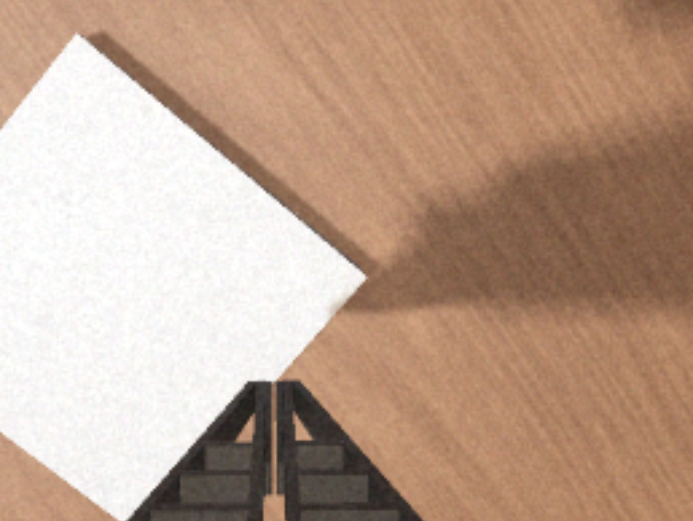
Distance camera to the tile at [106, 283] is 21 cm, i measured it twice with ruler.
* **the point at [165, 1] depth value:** 20.5 cm.
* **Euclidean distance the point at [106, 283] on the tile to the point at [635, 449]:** 17.2 cm.
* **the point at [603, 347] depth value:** 24 cm.
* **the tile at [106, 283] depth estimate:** 21 cm.
